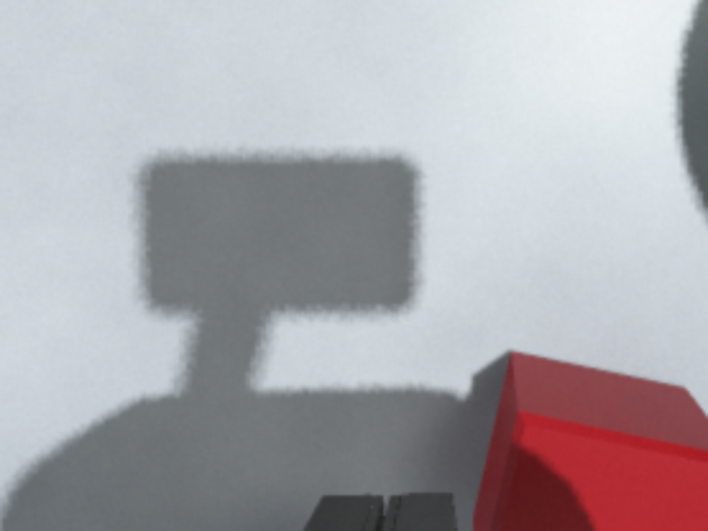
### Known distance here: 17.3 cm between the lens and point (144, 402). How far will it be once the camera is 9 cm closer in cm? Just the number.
8.3

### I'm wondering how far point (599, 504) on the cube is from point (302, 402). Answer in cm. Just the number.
6.6

